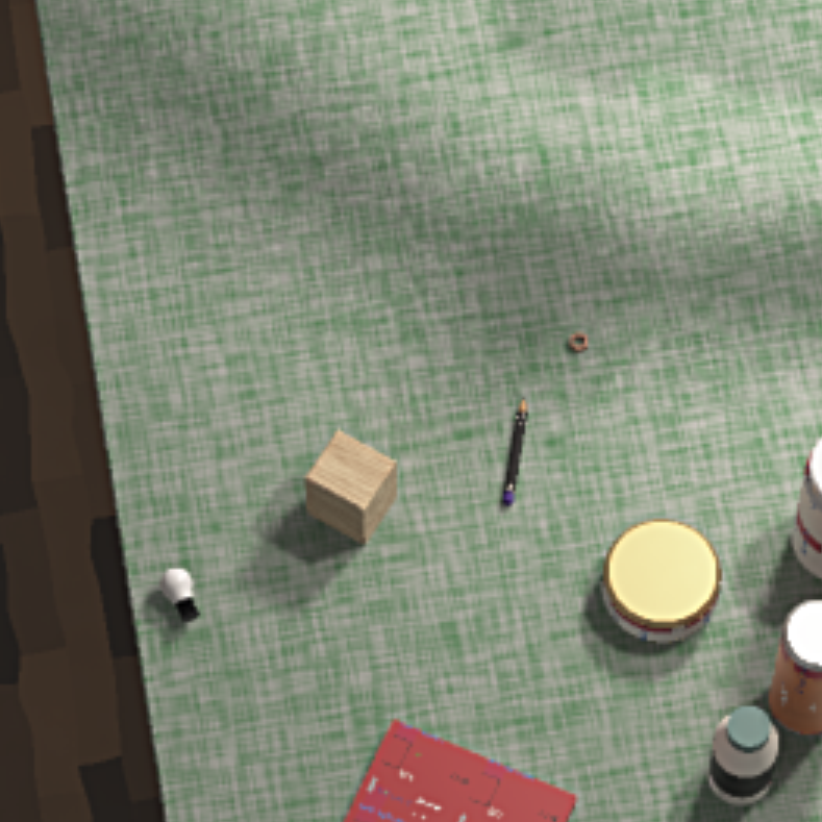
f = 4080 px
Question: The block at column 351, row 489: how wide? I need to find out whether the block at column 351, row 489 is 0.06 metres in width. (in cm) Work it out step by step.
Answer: Distance ~ 293.7 cm
Endpoints: (313, 466), (389, 508)
Size in pixels = sqrt((389 - 313)**2 + (508 - 466)**2) = 87 px
Physical size = distance * size in pixels / focal length = 293.7 * 87 / 4080 = 6.3 cm
